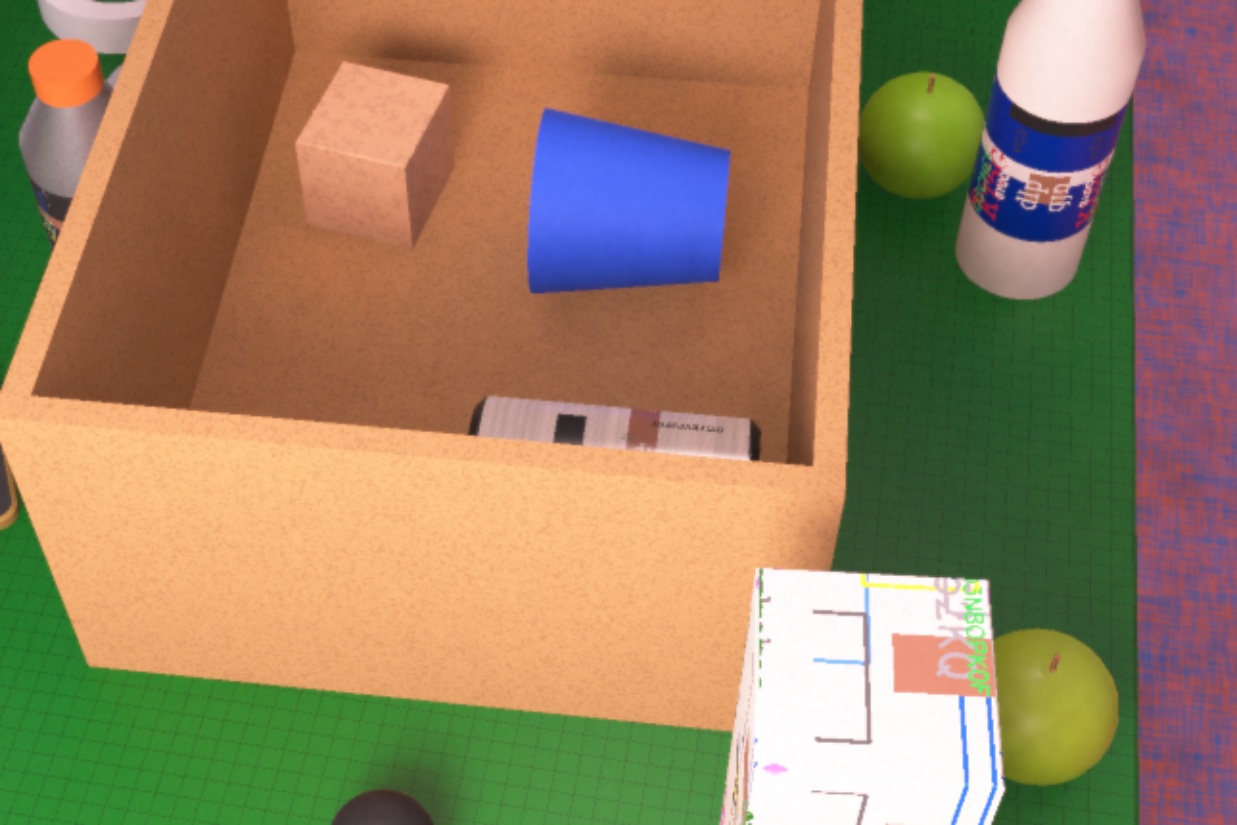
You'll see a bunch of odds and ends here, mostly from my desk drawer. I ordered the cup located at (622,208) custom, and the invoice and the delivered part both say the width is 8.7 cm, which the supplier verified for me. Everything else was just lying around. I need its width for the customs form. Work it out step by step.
Actual size ≈ 8.7 cm (your figure)
So the width is 8.7 cm.
